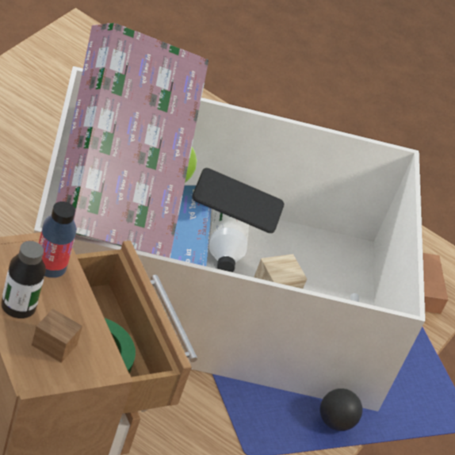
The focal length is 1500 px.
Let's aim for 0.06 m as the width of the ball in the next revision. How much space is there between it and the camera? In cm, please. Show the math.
Physical size ≈ 6.4 cm
Endpoints: (326, 394), (356, 424)
Apparent size = √((356 - 326)² + (424 - 394)²) = 42 px
Depth = focal length × physical size / apparent size = 1500 × 6.4 / 42 = 228.6 cm
